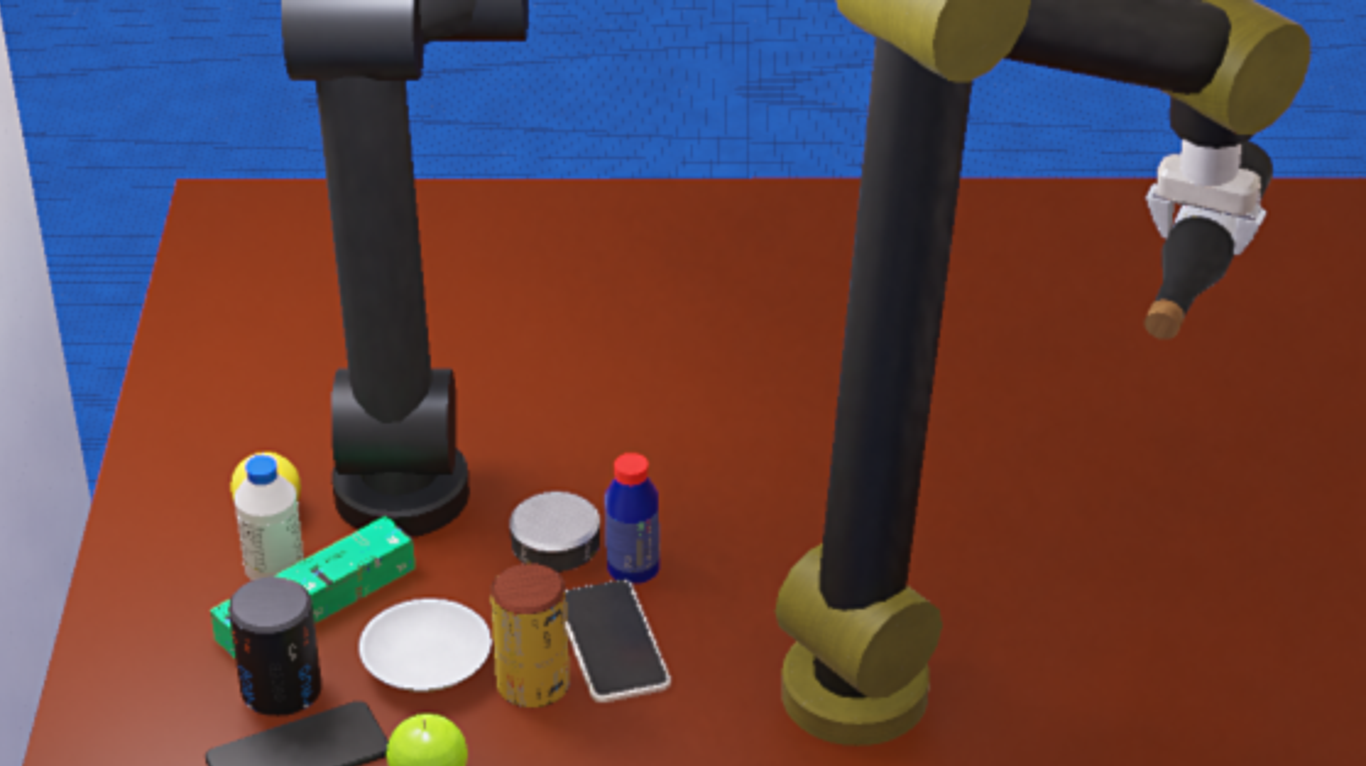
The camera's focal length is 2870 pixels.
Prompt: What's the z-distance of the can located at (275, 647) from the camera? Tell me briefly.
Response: Roughly 8 feet.

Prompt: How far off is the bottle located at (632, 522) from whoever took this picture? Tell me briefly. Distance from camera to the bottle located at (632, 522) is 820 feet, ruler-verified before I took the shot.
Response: I think there's been a mix-up: it looks like 9 feet, not 820 feet.

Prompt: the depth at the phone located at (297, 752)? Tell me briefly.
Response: 8 feet or so.

